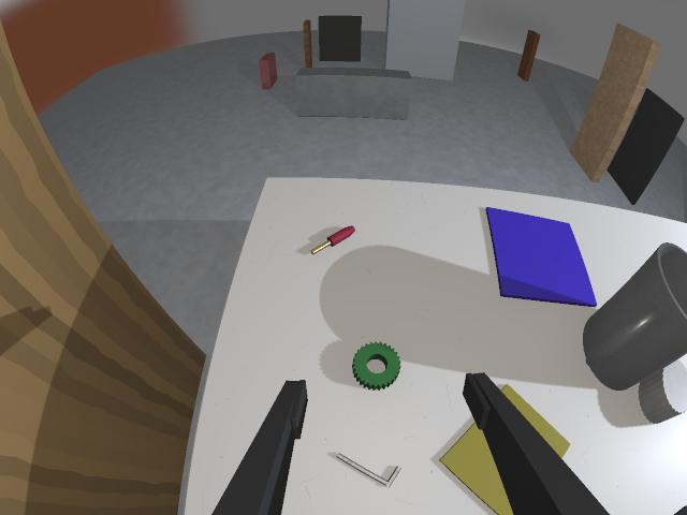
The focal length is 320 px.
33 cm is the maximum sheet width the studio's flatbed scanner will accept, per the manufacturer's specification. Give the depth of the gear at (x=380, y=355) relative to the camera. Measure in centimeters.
I'd say 19 cm.
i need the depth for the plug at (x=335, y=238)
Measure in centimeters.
Estimated at 25 cm.
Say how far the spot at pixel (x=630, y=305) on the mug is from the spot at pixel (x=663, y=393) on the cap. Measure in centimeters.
9 cm or so.
